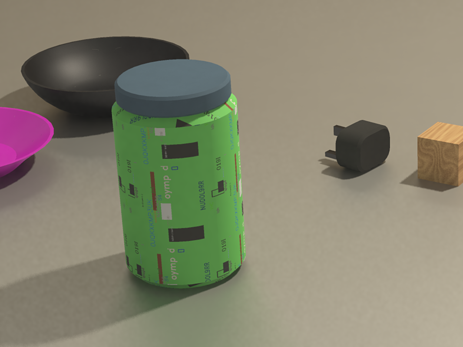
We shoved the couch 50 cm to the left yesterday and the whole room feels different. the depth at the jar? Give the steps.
Real span ≈ 8.4 cm
Edge pixels: (118, 177), (240, 170)
Apparent span = √((240 - 118)² + (177 - 170)²) = 122 px
Focal length ≈ 1450 px
Depth = focal length · real span / apparent span = 1450 · 8.4 / 122 = 99.8 cm
